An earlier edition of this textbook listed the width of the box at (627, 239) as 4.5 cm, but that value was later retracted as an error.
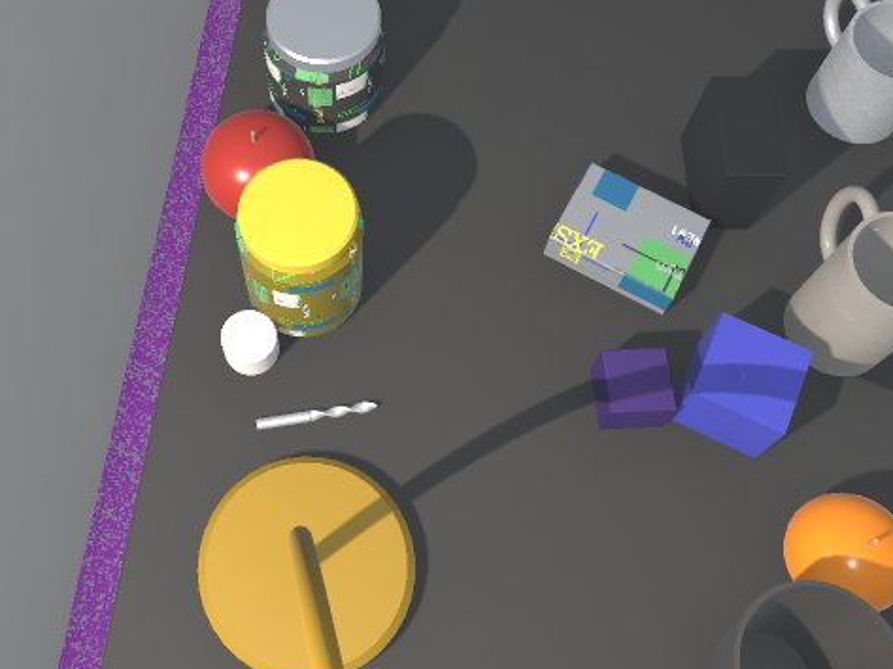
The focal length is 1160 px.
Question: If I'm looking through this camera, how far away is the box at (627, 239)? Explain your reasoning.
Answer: Actual span ~ 8.7 cm
Edges: (567, 207), (687, 267)
Apparent span = sqrt((687 - 567)**2 + (267 - 207)**2) = 134 px
Depth = focal length * actual span / apparent span = 1160 * 8.7 / 134 = 75.3 cm
